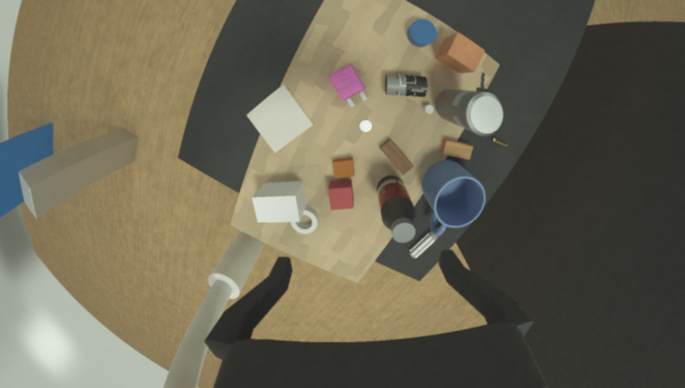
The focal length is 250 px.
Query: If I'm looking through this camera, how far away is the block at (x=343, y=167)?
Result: Along the camera's viewing axis, the block at (x=343, y=167) is 408 millimetres out.
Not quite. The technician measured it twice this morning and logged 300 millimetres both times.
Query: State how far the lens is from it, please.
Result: The range from the camera to the block at (x=343, y=167) is 300 millimetres.
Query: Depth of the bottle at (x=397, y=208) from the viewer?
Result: The z-distance from the camera to the bottle at (x=397, y=208) is 241 millimetres.
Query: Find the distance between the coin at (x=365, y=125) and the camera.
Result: The coin at (x=365, y=125) has a depth from the camera of 289 millimetres.
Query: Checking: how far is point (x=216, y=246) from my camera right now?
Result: The depth at point (x=216, y=246) is 983 millimetres.
